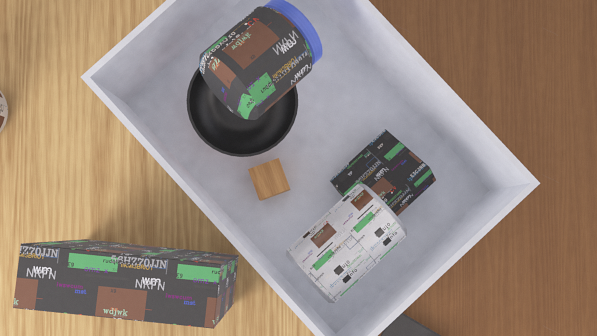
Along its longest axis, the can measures 4.3 inches.
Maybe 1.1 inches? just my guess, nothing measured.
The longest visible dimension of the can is 4.3 inches.
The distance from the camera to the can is 31.6 inches.
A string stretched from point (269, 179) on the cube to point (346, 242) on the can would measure 5.9 inches.
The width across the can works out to 2.8 inches.
